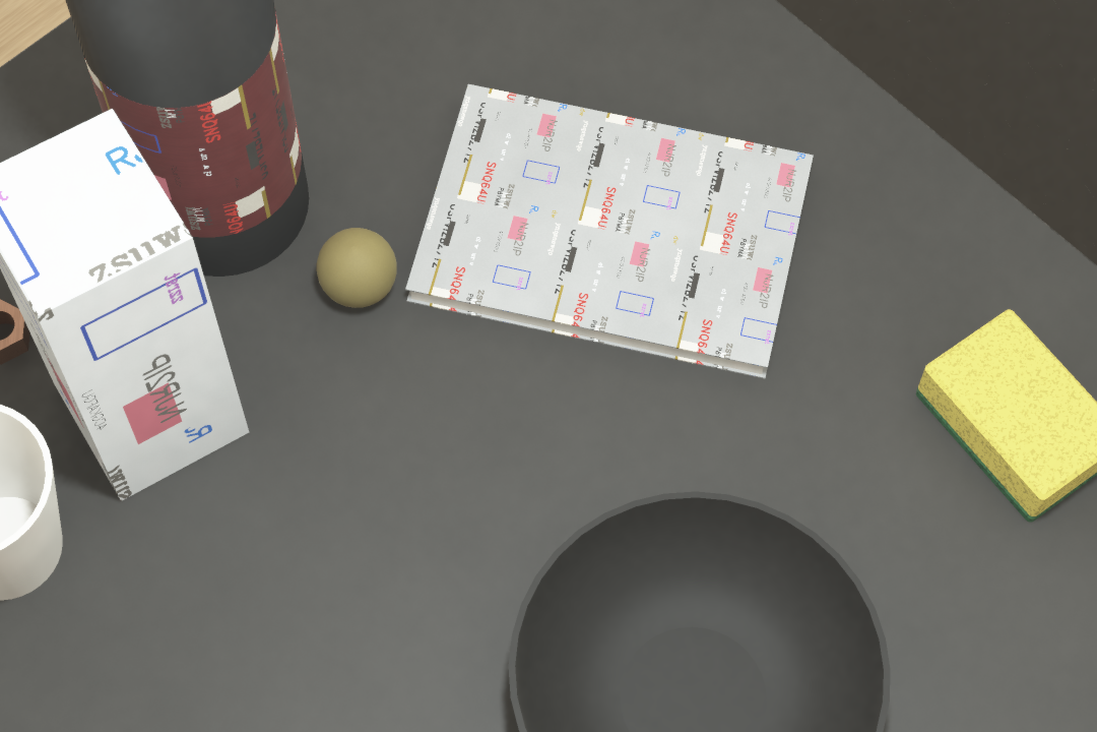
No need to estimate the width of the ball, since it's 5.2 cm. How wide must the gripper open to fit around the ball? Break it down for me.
True size ≈ 5.2 cm, as given
So the width is 5.2 cm.
